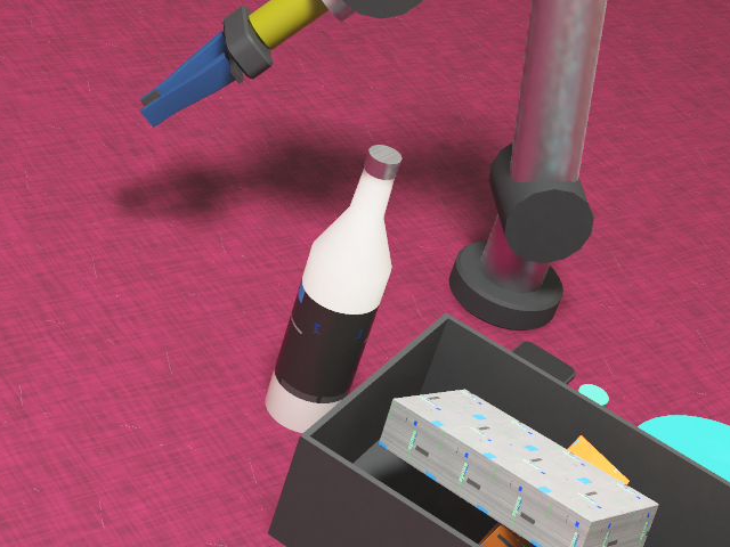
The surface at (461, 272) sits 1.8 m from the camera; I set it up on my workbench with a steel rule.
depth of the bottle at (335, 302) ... 1.48 m
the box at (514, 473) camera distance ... 1.36 m
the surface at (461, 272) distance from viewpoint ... 1.8 m
